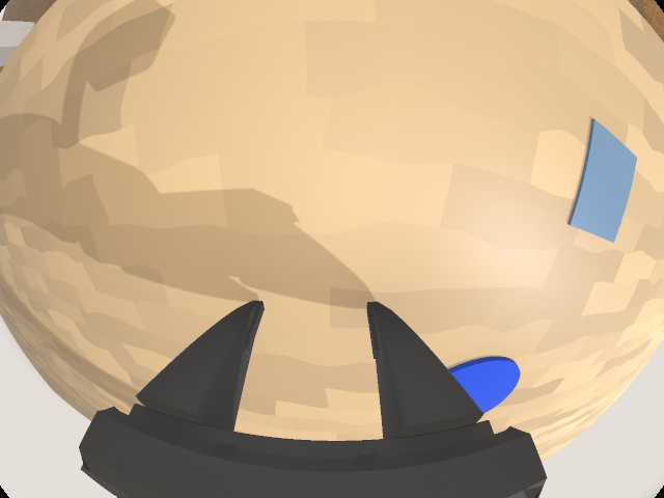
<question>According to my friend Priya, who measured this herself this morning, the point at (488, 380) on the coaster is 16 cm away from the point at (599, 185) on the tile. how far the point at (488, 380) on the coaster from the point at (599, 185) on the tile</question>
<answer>16 cm</answer>
